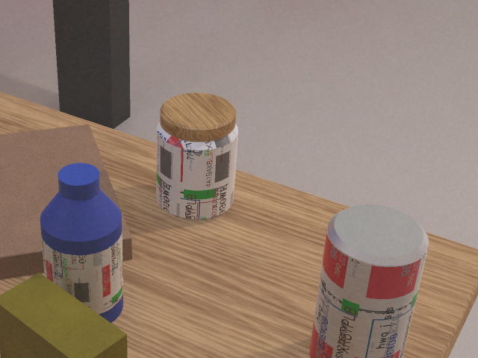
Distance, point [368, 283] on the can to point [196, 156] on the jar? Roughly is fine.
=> 23 cm
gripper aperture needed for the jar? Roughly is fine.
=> 7 cm
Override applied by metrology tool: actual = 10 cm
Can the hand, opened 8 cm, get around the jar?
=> no
